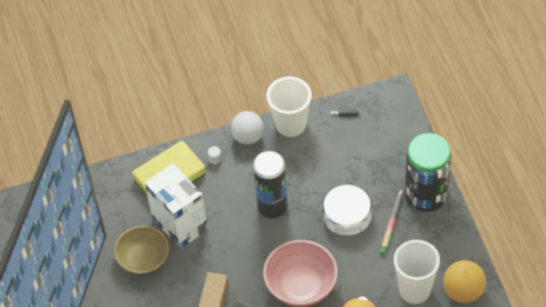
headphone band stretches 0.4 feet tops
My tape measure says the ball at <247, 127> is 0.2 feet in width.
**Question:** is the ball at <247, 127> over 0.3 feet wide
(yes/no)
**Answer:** No.

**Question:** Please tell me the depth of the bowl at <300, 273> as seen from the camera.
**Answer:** 10.3 feet.

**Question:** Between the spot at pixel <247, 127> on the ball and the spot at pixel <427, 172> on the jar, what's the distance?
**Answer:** 1.3 feet.

